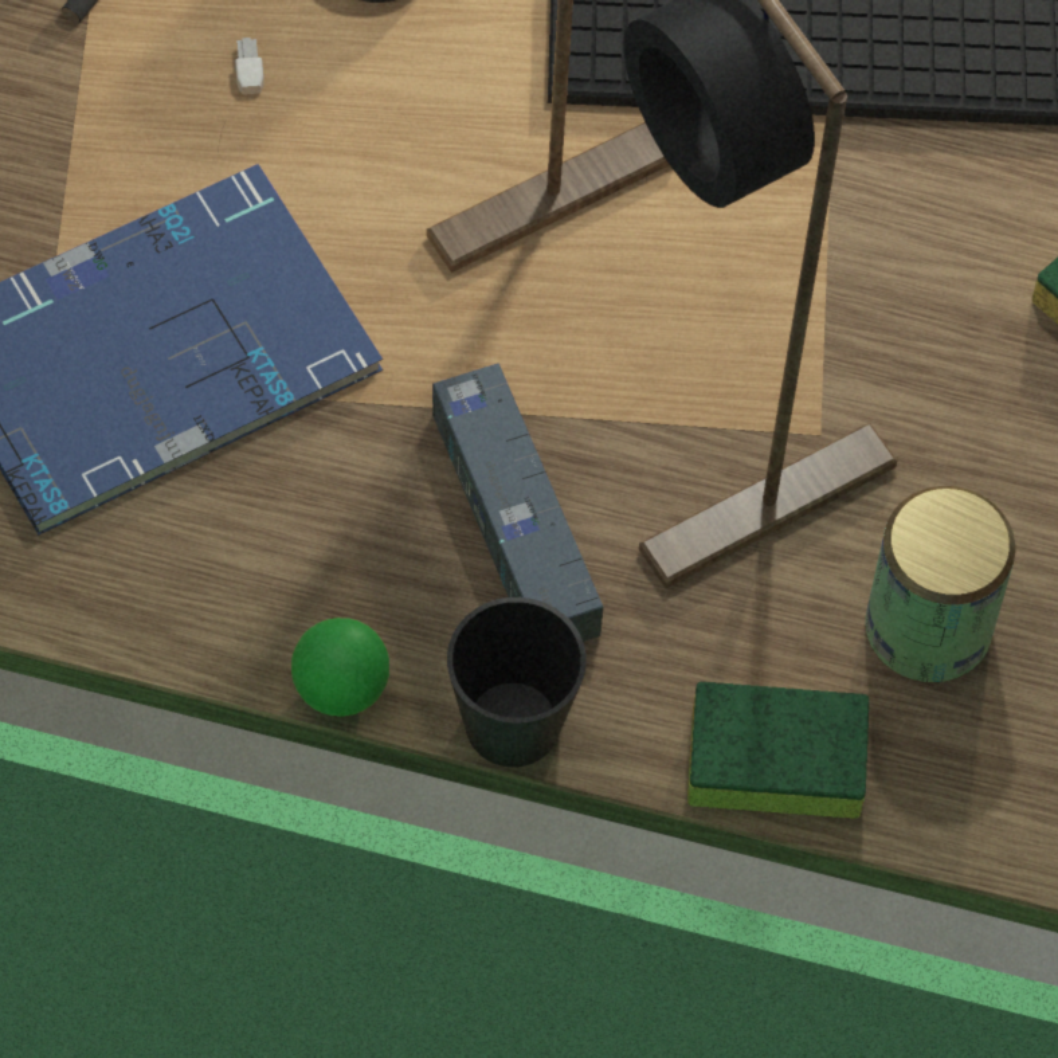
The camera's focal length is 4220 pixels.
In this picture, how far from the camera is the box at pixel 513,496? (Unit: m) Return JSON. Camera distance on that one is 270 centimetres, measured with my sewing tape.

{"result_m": 2.7}

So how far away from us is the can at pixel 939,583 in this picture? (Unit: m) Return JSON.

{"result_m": 2.6}

